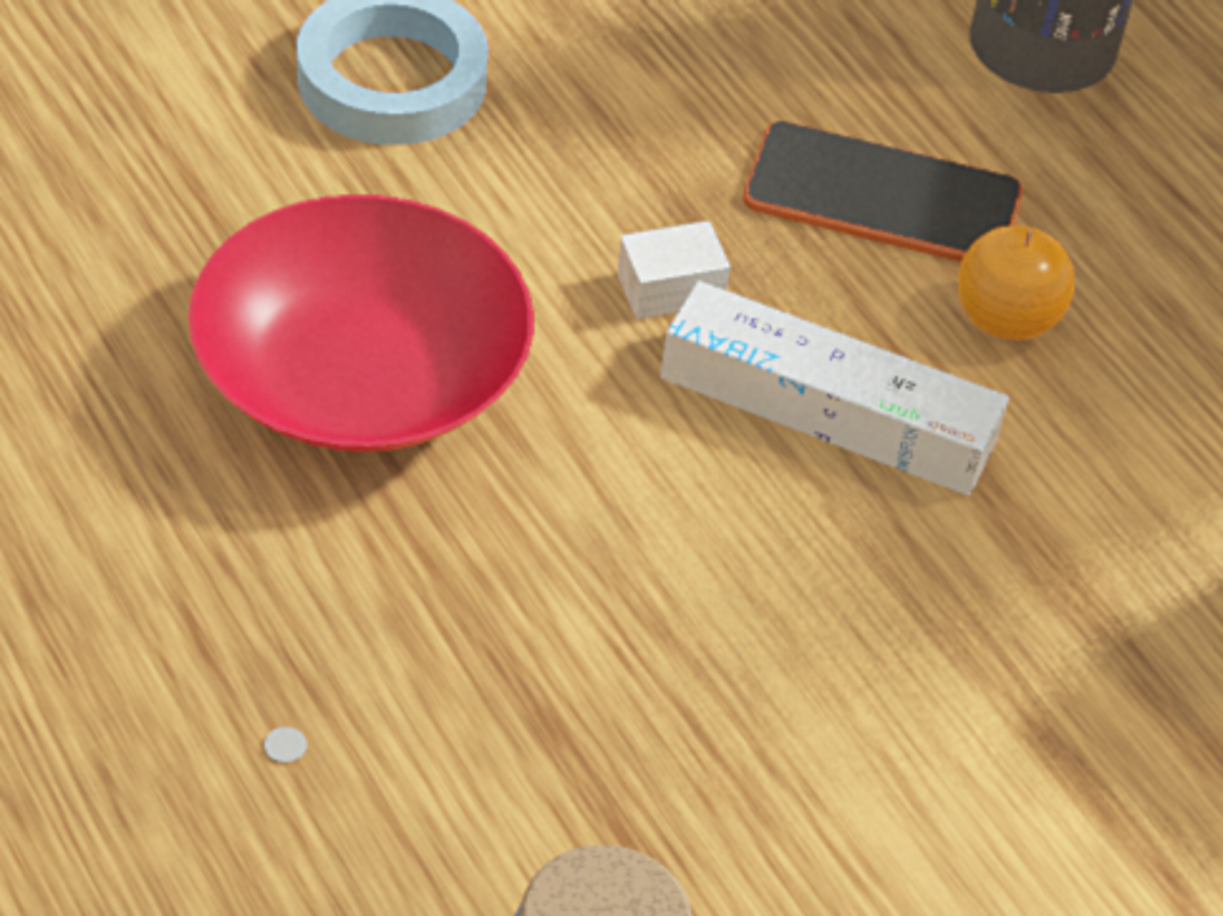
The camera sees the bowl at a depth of 1.48 metres.
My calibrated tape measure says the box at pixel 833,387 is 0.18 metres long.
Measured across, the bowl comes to 0.18 metres.
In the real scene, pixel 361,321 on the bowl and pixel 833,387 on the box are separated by 0.26 metres, point to point.
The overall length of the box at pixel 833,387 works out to 0.18 metres.
